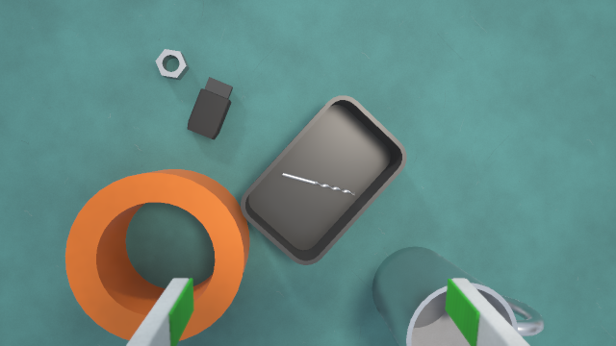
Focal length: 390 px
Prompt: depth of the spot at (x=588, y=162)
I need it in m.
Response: 0.321m

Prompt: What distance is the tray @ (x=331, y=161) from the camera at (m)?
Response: 0.302m

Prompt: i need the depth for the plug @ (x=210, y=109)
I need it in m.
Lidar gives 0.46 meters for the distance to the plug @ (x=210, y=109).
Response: 0.46m

